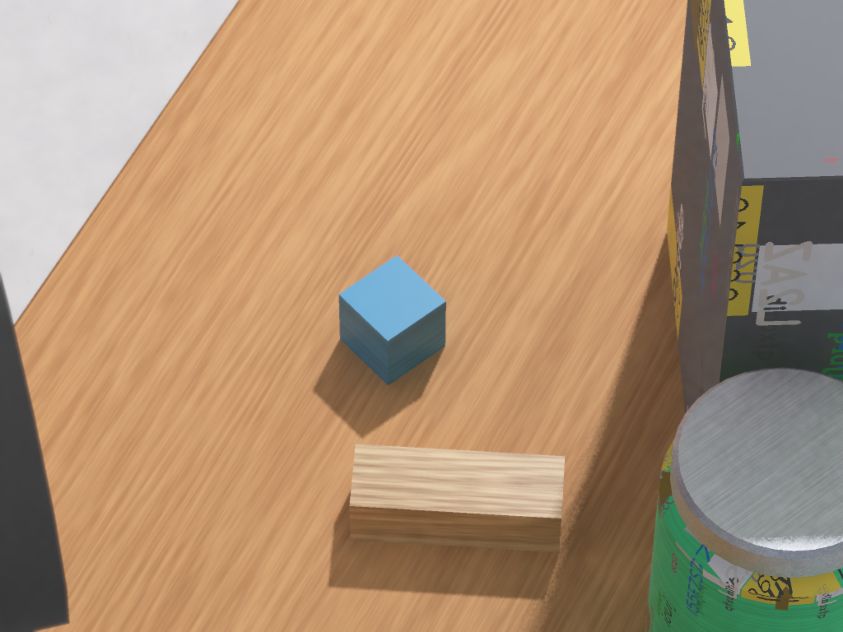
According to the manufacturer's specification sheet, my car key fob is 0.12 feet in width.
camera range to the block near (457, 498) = 4 feet
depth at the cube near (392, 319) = 5 feet
